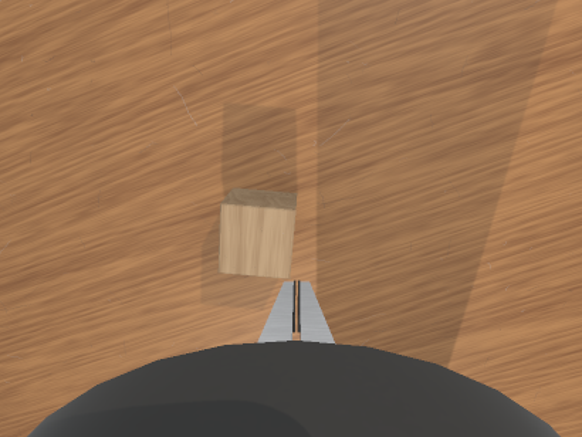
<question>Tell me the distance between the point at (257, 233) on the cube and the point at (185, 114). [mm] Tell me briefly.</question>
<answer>Close to 91 mm.</answer>
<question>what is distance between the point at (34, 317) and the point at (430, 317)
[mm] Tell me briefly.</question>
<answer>291 mm</answer>
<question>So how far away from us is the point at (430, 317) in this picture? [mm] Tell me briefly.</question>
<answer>Somewhere near 278 mm.</answer>
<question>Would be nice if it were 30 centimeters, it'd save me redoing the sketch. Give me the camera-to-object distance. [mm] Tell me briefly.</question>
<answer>The point at (430, 317) sits about 278 mm away.</answer>
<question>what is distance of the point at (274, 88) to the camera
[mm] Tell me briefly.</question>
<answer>That's 236 mm.</answer>
